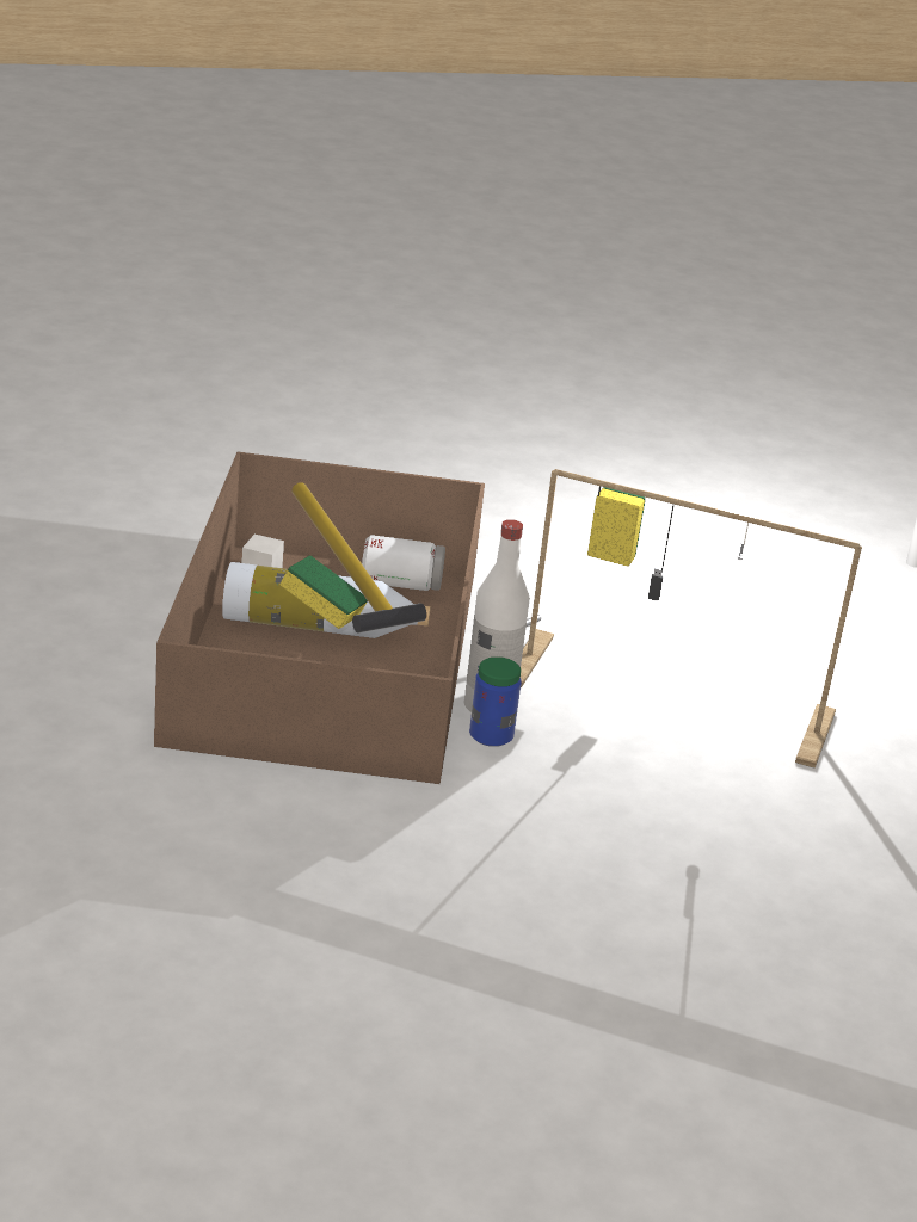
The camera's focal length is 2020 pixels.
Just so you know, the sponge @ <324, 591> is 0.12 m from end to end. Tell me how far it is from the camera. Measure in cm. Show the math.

Actual size ≈ 12.0 cm (from the question)
Edge pixels: (291, 567), (354, 614)
Size in the image = √((354 − 291)² + (614 − 567)²) = 79 px
Distance from the camera = focal length × actual size ÷ size in the image = 2020 × 12.0 ÷ 79 = 306.8 cm
